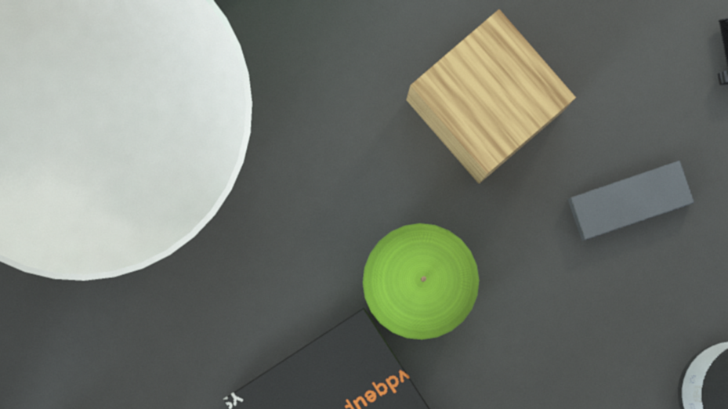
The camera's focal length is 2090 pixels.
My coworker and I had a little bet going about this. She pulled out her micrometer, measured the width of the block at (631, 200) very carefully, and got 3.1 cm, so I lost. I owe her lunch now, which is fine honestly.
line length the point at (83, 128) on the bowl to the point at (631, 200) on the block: 38.6 cm
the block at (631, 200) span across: 3.1 cm
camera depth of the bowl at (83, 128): 146.3 cm
